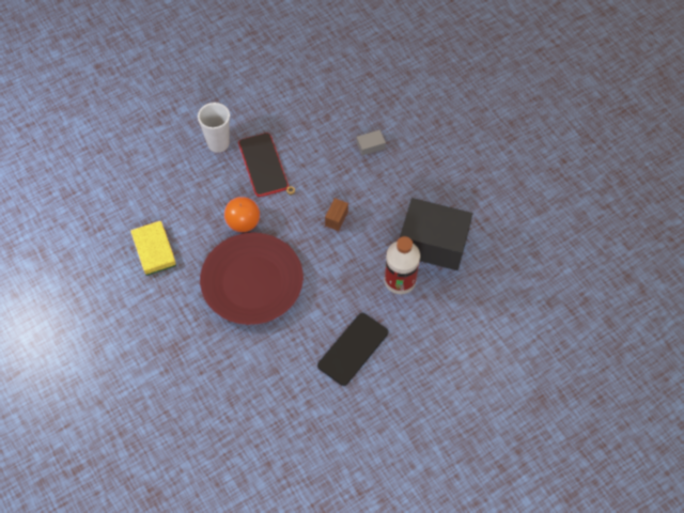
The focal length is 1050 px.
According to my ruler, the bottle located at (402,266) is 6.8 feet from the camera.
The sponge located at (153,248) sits 7.2 feet from the camera.
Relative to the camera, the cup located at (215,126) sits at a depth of 7.6 feet.
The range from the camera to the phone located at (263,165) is 7.6 feet.
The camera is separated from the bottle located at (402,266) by 6.8 feet.
